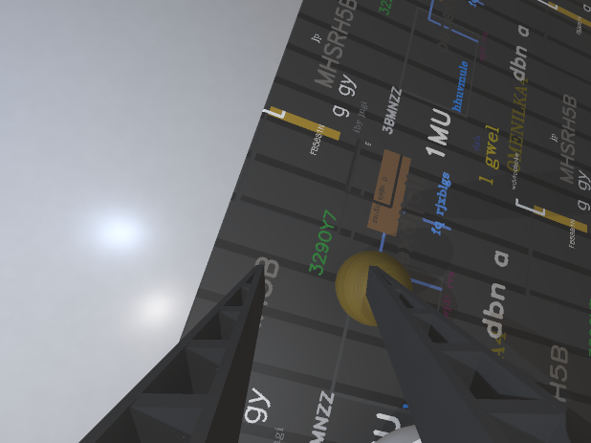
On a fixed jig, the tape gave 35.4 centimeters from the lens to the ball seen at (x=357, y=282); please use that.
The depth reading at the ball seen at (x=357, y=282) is 35.4 centimeters.
